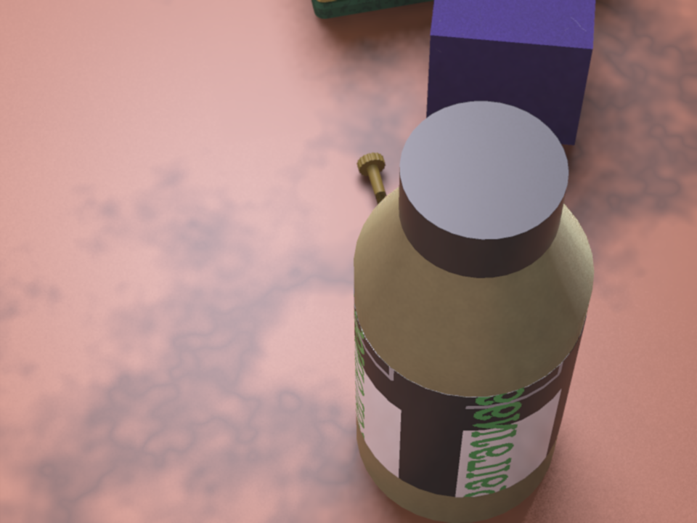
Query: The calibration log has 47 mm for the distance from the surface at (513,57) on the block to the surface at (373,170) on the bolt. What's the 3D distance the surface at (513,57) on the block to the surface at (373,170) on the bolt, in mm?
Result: 47 mm
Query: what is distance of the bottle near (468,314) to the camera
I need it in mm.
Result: 288 mm
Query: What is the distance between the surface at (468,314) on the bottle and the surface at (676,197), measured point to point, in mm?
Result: 135 mm
